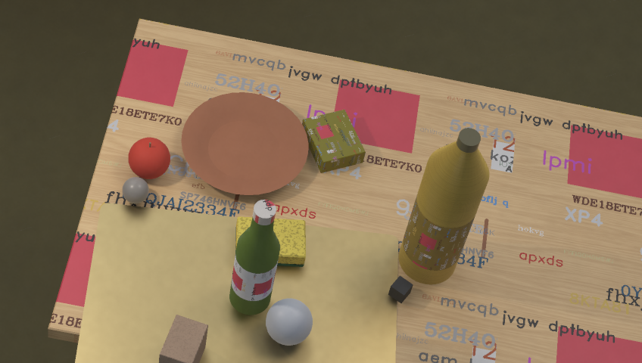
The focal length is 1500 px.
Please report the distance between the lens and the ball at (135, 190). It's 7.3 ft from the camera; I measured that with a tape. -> 7.3 ft
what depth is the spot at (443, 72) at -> approximately 11.2 ft
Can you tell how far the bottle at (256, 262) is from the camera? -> approximately 6.7 ft
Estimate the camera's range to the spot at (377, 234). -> approximately 7.5 ft
